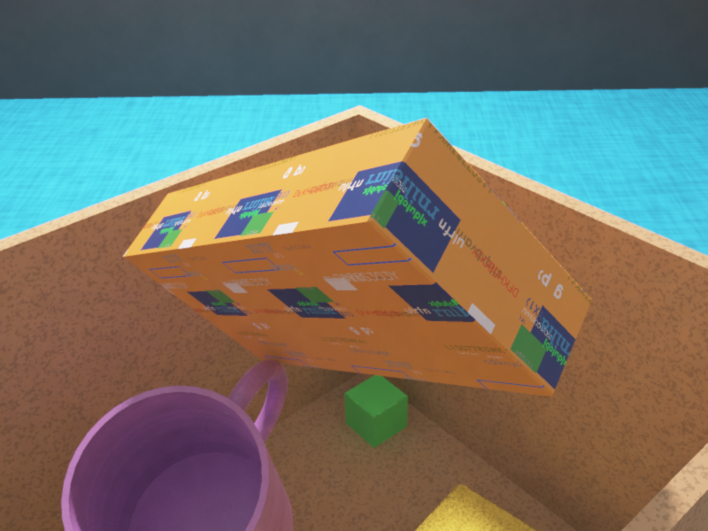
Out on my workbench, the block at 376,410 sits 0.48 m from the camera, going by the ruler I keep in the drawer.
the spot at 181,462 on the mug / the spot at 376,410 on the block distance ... 0.145 m
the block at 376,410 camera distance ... 0.48 m
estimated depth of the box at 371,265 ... 0.207 m
